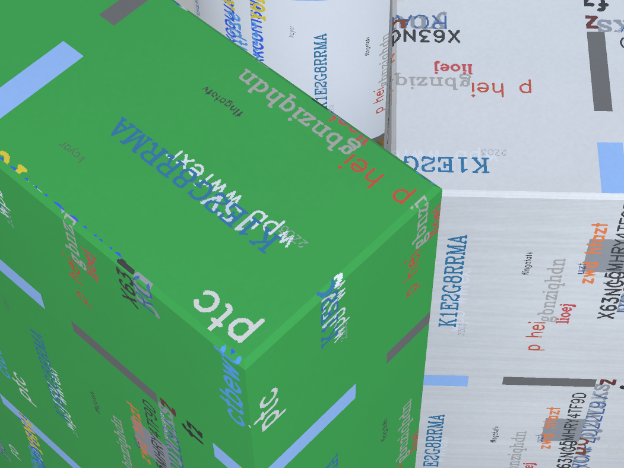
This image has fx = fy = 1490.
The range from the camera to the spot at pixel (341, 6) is 35.9 centimeters.
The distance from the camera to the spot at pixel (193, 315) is 18.4 centimeters.
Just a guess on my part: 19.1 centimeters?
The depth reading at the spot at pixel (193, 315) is 18.4 centimeters.
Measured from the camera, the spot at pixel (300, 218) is 19.2 centimeters away.
